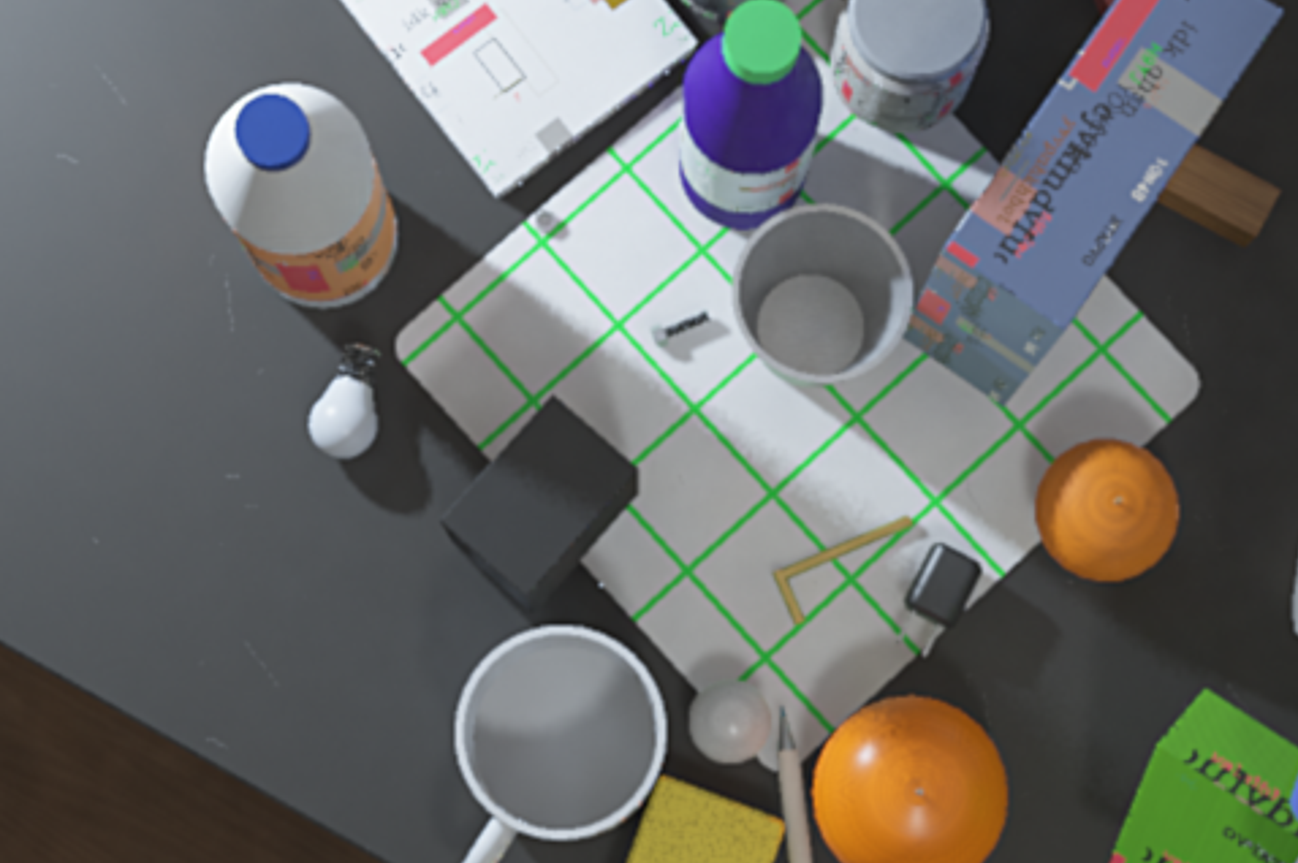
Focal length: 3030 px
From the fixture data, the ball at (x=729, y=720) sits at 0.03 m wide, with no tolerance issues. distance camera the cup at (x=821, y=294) 1.21 m
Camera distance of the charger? 1.17 m
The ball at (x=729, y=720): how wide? 0.03 m
